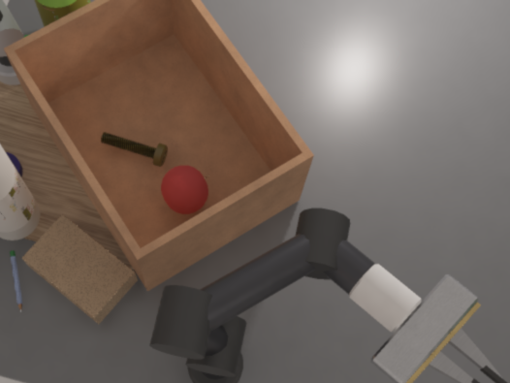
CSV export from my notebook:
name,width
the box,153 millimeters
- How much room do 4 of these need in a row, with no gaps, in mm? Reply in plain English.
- Going by the figure you gave, it's 612 millimeters.
